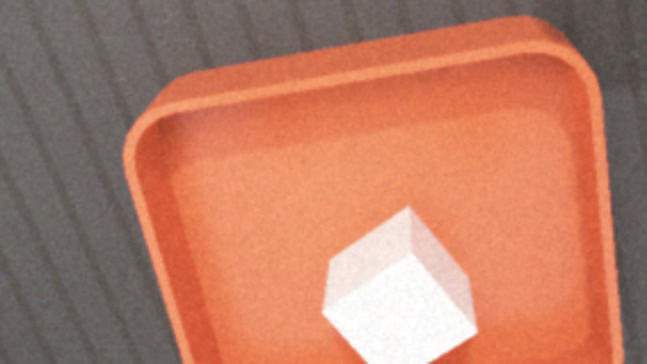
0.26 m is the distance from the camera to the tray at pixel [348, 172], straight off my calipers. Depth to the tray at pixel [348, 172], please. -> You said it's 0.26 m.
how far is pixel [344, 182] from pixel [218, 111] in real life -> It comes to 0.043 m.
